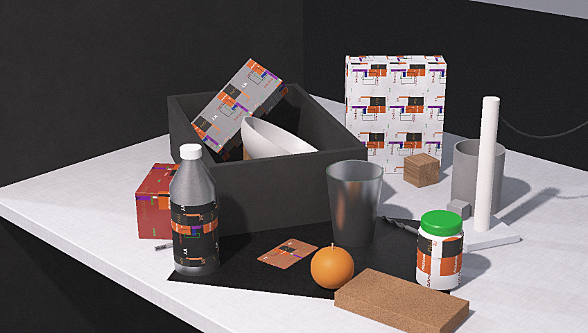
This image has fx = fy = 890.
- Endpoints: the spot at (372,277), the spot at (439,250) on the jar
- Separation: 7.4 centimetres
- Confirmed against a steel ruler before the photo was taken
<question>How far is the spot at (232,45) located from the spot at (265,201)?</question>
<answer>I get 44.6 centimetres.</answer>
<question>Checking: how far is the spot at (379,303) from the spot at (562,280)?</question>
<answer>Straight line: 21.2 centimetres.</answer>
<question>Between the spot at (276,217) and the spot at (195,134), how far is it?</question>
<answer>15.1 centimetres</answer>
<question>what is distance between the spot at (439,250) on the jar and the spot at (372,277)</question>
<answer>Straight line: 7.4 centimetres.</answer>
